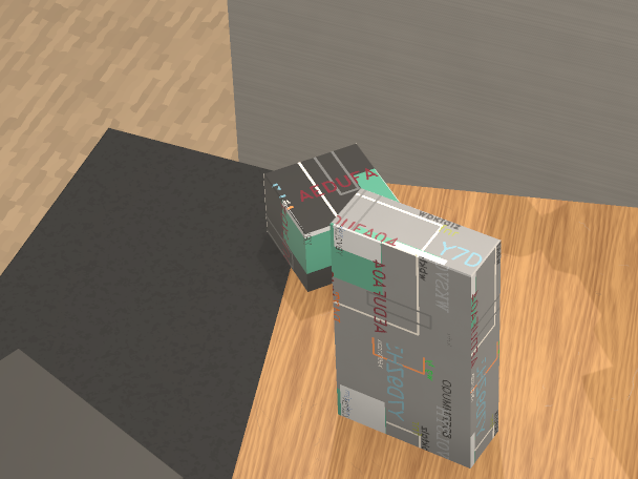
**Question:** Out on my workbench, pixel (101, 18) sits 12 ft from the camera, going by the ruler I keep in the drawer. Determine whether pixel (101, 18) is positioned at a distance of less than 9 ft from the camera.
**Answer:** nope

